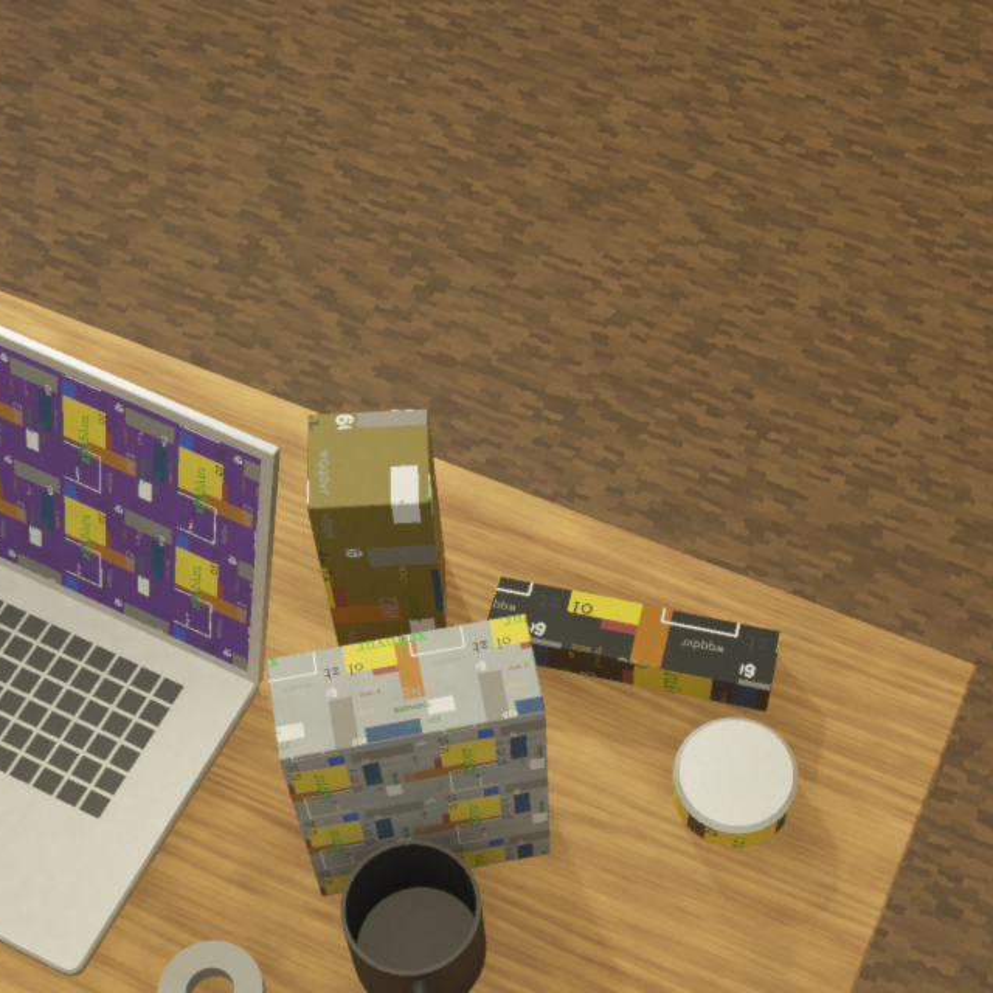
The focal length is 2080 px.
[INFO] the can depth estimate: 4.6 ft
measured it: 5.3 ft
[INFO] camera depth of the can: 5.3 ft
